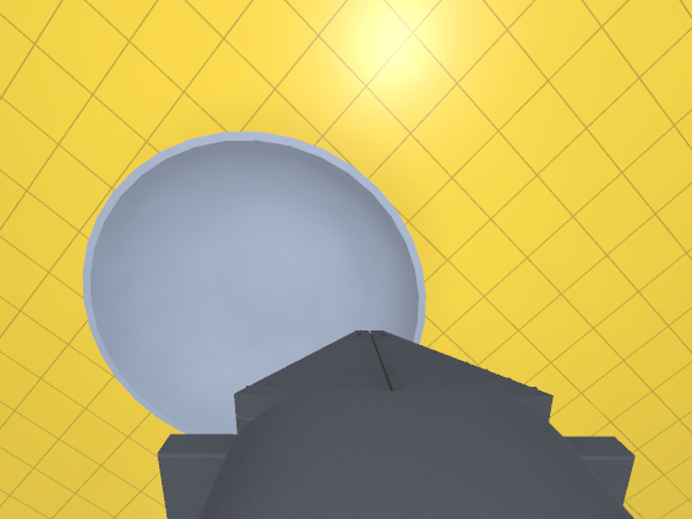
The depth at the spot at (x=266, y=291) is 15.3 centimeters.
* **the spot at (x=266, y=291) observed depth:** 15.3 centimeters.
